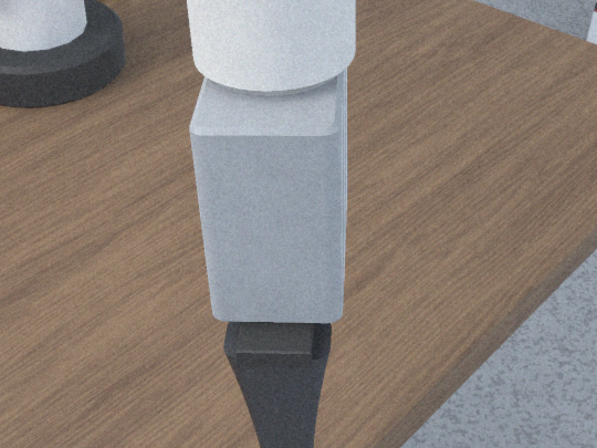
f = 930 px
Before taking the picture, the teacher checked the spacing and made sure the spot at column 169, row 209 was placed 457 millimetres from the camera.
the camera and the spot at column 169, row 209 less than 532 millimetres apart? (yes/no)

yes

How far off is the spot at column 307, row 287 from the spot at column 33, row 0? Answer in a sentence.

In the real scene, the spot at column 33, row 0 and the spot at column 307, row 287 are separated by 380 millimetres, point to point.

